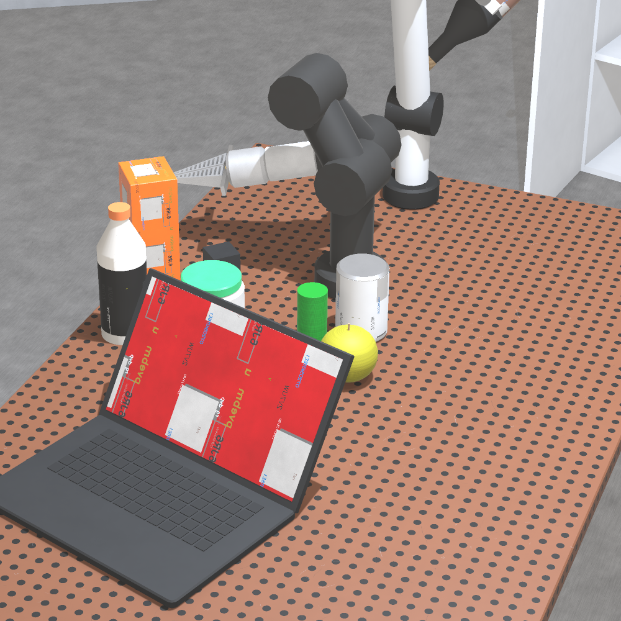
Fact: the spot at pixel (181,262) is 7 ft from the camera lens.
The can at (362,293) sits 6 ft from the camera.
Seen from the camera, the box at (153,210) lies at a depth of 7 ft.
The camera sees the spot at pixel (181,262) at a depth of 7 ft.
